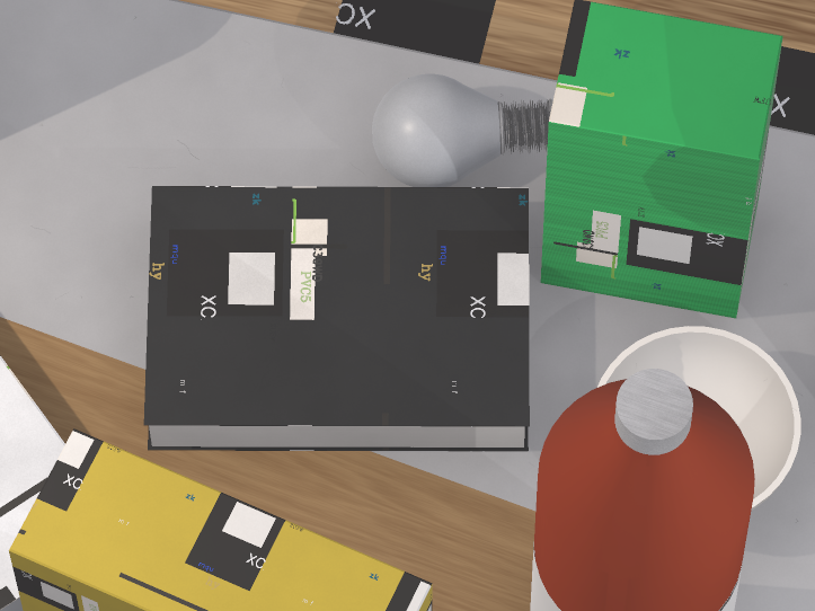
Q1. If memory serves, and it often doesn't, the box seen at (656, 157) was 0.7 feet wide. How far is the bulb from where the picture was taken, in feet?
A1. 7 feet

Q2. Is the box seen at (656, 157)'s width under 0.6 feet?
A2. Yes

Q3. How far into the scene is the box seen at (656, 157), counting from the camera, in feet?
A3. 6.6 feet

